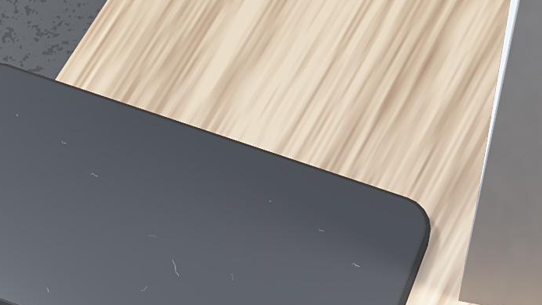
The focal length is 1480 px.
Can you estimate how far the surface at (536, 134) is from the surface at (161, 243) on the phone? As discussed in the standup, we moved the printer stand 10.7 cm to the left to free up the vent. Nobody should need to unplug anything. 13.7 cm.
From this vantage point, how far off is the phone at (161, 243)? 41.9 cm.
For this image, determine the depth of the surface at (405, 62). 45.1 cm.
